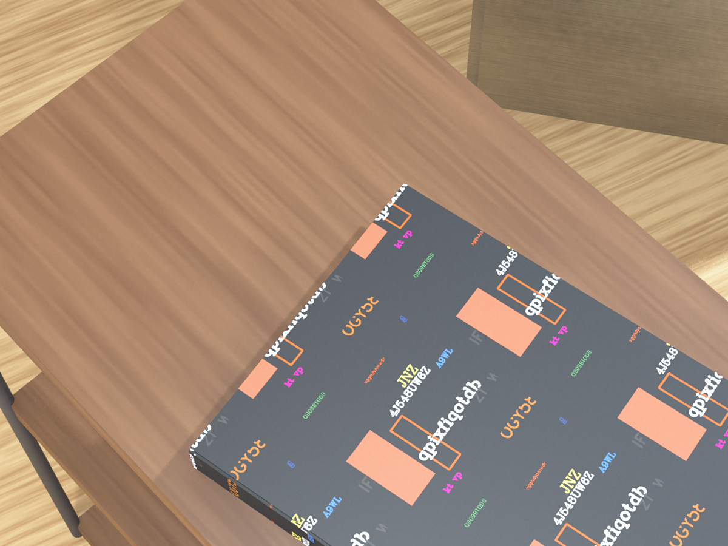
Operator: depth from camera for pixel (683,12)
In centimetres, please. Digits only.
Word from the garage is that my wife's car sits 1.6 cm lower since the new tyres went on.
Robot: 94.3
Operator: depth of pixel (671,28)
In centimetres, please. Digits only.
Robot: 95.9
